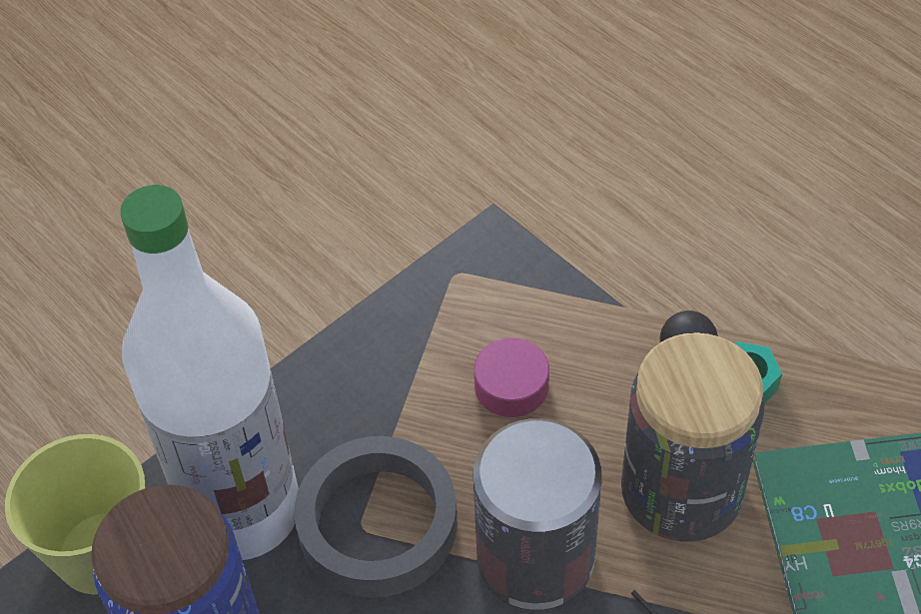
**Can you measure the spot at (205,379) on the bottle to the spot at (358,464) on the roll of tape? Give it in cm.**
19.9 centimetres

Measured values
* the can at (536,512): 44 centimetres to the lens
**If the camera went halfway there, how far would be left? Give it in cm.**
22 centimetres

